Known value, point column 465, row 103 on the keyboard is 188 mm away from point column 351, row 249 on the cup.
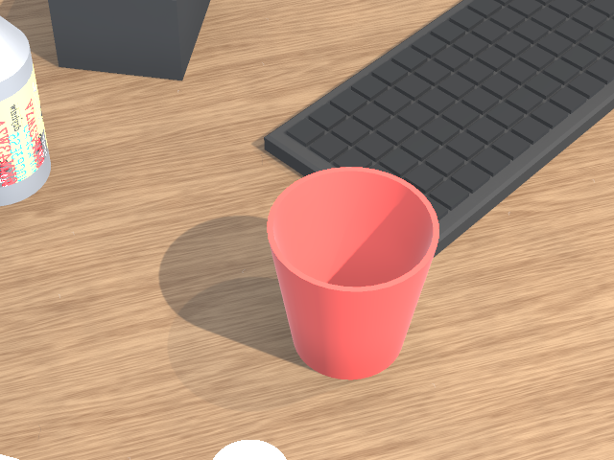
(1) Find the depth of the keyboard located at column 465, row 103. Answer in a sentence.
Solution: The keyboard located at column 465, row 103 has a depth from the camera of 970 mm.
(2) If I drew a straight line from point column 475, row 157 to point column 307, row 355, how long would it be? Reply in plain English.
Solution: Straight-line distance, point column 475, row 157 to point column 307, row 355: 205 mm.
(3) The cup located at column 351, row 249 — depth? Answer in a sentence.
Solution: The distance from the camera to the cup located at column 351, row 249 is 840 mm.
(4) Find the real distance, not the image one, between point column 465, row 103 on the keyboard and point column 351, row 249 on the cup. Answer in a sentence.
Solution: Taking depth into account, point column 465, row 103 on the keyboard and point column 351, row 249 on the cup are 188 mm apart.
